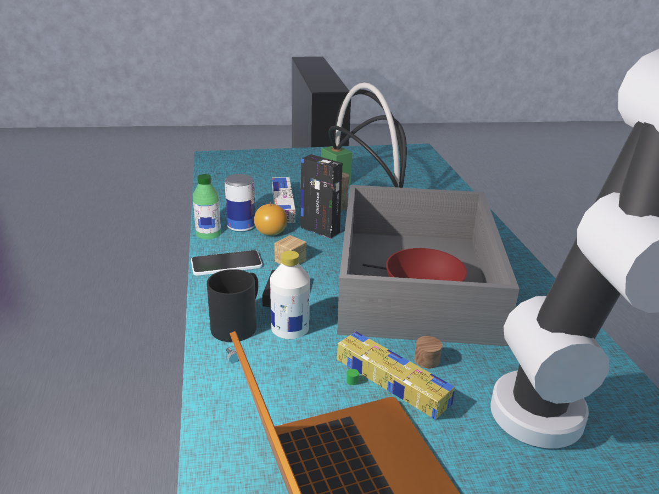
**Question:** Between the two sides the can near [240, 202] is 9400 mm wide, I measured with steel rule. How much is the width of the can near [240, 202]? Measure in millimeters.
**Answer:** That 9400 mm doesn't fit this picture. I'd estimate 64 mm.

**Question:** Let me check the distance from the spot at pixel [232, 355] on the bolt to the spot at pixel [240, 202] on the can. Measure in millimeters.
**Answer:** 471 mm

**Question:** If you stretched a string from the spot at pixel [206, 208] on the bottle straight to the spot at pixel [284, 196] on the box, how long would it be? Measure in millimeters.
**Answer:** 230 mm

